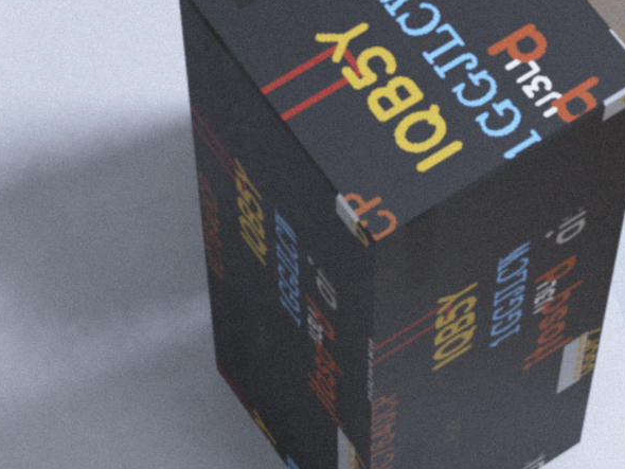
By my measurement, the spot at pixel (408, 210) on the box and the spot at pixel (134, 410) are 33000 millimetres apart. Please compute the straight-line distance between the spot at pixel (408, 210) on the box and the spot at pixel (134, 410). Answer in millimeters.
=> 33000 millimetres can't be right. It looks like about 213 millimetres.
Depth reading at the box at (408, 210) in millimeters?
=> Maybe 563 millimetres.
